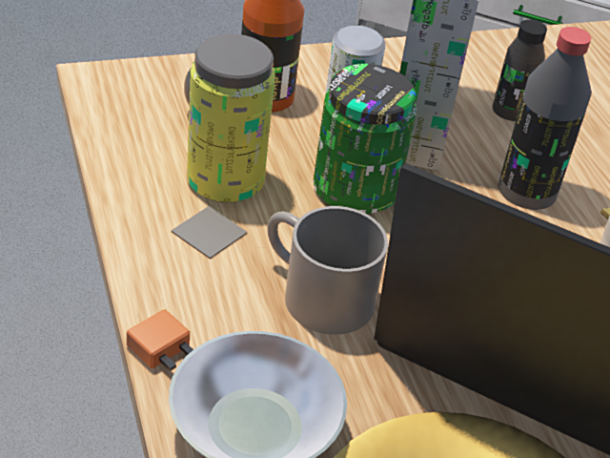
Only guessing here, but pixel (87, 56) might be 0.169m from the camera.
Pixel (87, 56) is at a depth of 2.75m.
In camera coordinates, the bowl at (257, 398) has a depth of 0.911m.
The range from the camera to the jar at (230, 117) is 1.019m.
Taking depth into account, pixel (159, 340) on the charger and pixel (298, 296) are 0.128m apart.
